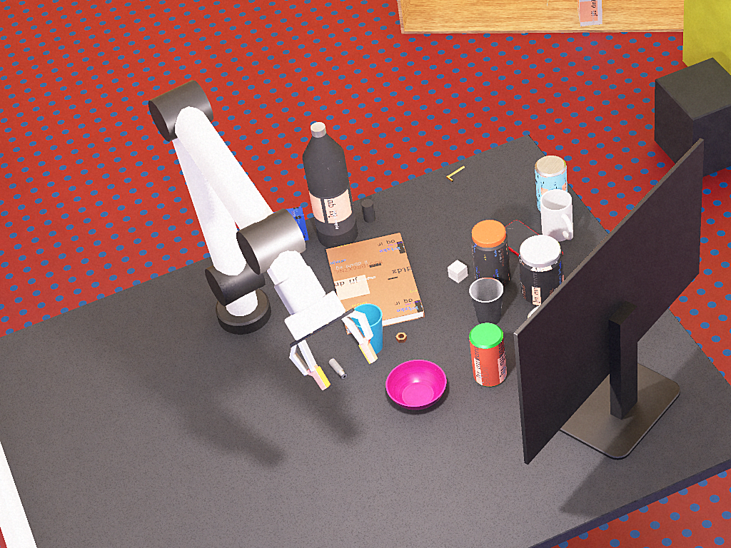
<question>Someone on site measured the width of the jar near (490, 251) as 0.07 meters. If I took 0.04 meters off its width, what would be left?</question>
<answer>Going by the figure you gave, it's 0.03 meters.</answer>
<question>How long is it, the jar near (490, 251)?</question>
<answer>It's 0.12 meters long.</answer>
